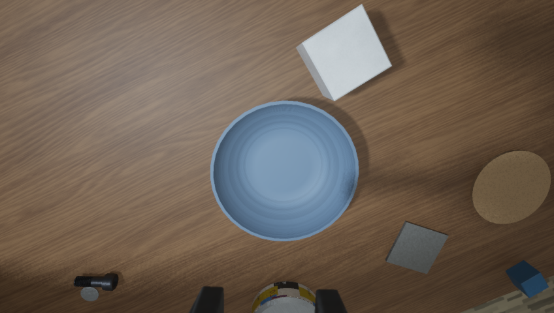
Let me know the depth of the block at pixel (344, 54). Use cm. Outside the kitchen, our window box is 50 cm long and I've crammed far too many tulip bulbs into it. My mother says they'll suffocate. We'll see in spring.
24.5 cm.
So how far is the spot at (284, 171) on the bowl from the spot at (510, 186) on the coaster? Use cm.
25.5 cm.
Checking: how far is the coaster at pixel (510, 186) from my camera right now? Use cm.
33.9 cm.
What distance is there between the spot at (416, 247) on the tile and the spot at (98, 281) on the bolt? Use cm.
37 cm.
